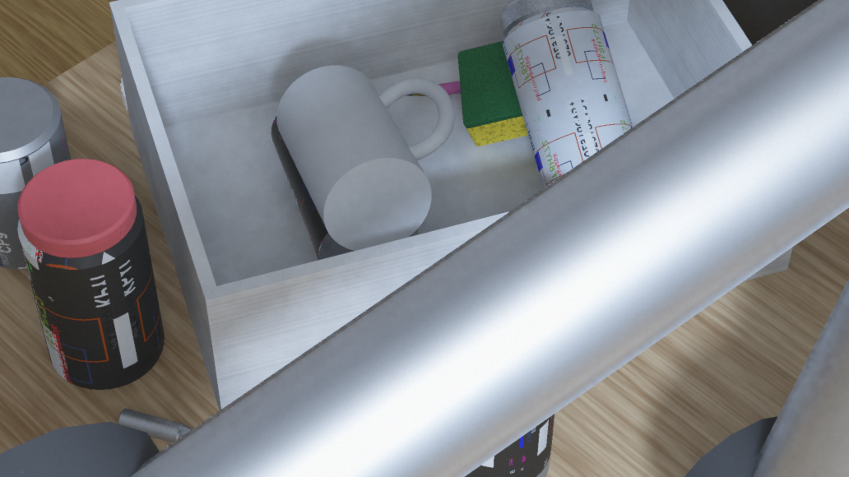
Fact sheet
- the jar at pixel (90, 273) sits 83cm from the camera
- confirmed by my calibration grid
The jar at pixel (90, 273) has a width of 5.7cm.
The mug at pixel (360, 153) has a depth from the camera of 84.3cm.
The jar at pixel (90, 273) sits 83cm from the camera.
